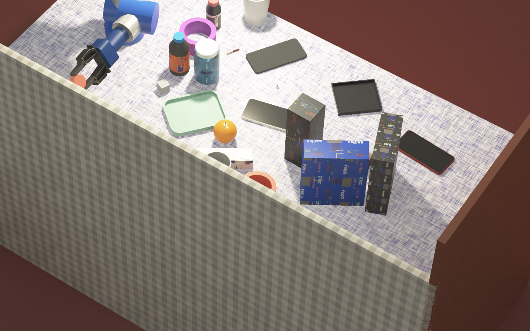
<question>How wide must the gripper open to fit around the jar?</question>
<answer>Approx. 0.07 meters.</answer>
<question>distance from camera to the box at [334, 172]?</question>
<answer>Approx. 4.05 meters.</answer>
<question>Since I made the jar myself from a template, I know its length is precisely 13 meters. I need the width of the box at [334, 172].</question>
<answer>Approx. 0.17 meters.</answer>
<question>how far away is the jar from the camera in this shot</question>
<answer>Approx. 4.32 meters.</answer>
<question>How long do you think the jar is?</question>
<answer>Roughly 0.13 meters. The 13 meters figure must have the wrong number or unit.</answer>
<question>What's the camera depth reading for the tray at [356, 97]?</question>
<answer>Approx. 4.39 meters.</answer>
